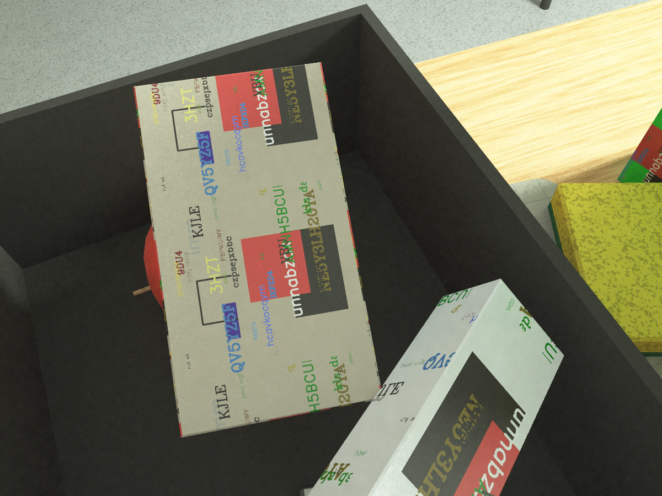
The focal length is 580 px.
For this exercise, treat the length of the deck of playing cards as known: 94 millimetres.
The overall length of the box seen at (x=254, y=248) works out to 140 millimetres.
